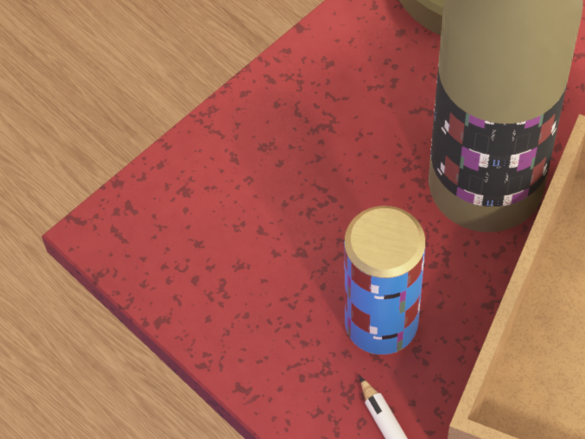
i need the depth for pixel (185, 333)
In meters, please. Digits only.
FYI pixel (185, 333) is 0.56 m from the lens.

0.56

